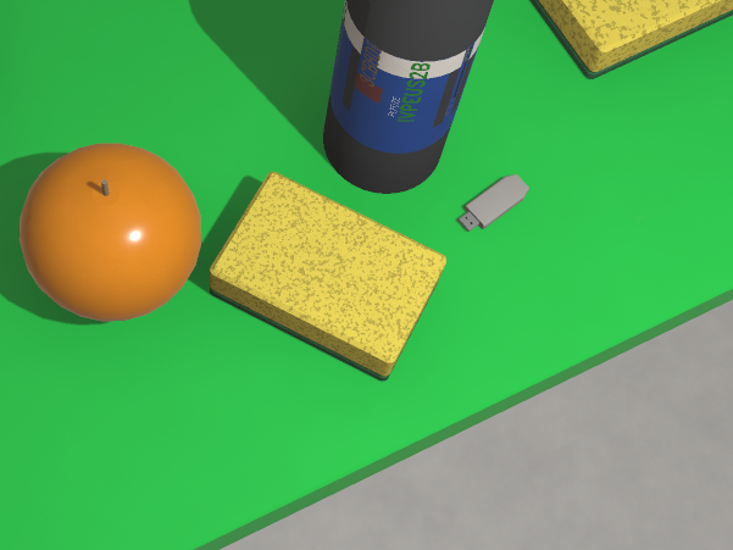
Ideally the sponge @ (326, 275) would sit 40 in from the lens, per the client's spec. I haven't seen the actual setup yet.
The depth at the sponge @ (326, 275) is 22 in.
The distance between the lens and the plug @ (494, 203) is 24 in.
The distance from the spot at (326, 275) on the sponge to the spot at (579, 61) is 8 in.
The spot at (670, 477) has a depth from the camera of 60 in.
